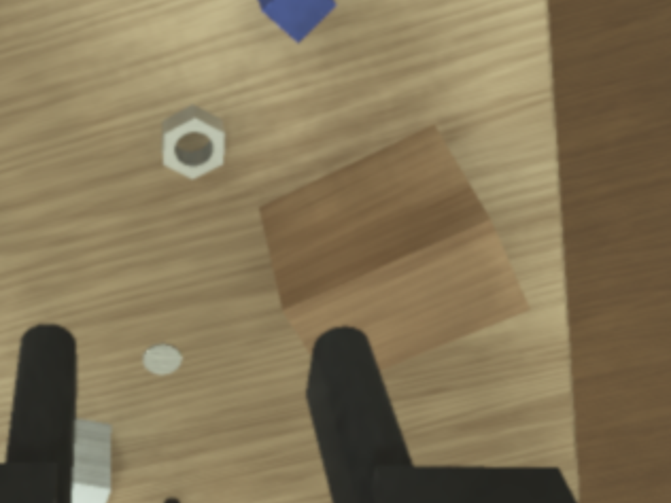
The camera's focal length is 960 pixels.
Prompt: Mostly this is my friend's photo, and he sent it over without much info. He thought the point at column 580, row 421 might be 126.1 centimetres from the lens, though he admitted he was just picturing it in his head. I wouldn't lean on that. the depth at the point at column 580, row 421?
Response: ~170.1 centimetres

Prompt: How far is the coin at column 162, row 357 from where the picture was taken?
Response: ~48.8 centimetres

